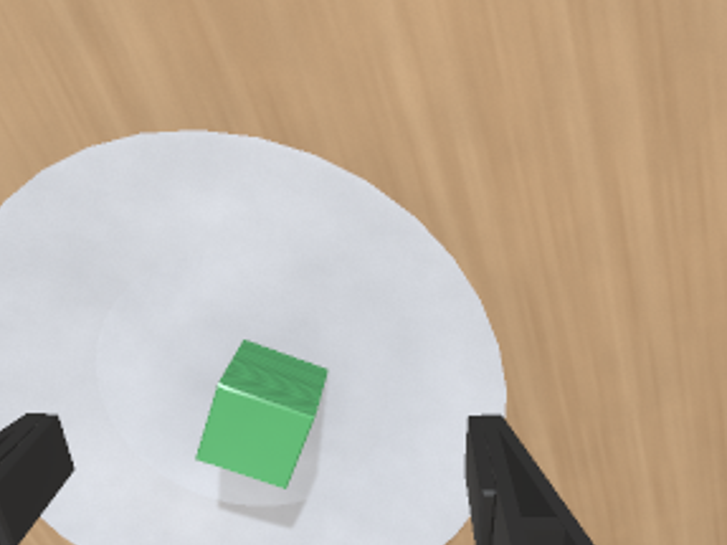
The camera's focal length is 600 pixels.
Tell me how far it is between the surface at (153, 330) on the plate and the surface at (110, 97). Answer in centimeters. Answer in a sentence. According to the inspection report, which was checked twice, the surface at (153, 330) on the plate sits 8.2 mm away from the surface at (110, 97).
That 8.2 mm doesn't fit this picture. I'd estimate 8.2 centimeters.

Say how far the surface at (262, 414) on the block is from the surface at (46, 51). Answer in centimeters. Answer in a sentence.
It's about 13.4 centimeters.

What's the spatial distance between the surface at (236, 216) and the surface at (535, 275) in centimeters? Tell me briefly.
approx 10.5 centimeters

